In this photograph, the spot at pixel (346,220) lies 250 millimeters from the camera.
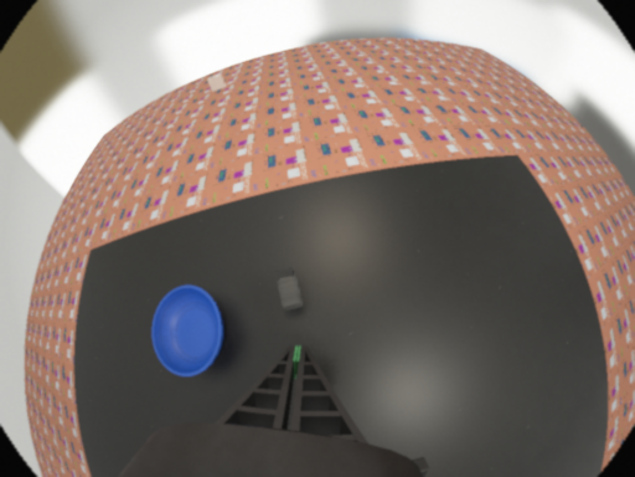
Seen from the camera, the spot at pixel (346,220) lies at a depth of 250 millimeters.
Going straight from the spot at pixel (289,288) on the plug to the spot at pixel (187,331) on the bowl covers 128 millimeters.
